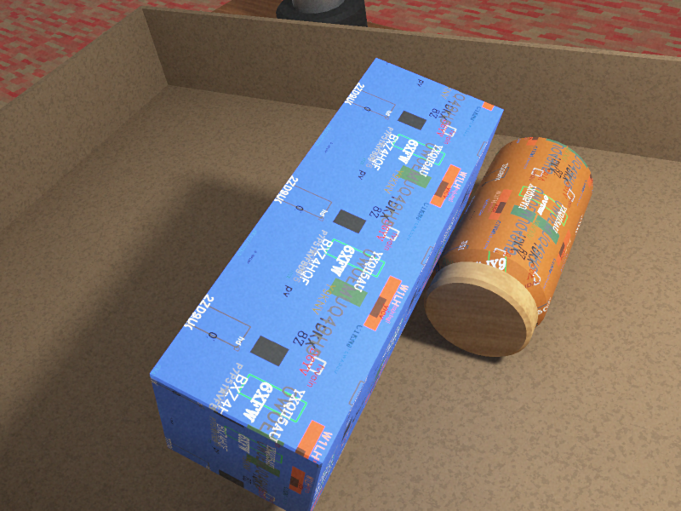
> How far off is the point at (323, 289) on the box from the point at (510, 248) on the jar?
120 millimetres
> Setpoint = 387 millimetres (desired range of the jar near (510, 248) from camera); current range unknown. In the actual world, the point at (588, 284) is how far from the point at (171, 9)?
399 millimetres
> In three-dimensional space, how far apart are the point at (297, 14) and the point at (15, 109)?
259 millimetres
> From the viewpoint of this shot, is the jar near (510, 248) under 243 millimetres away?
no
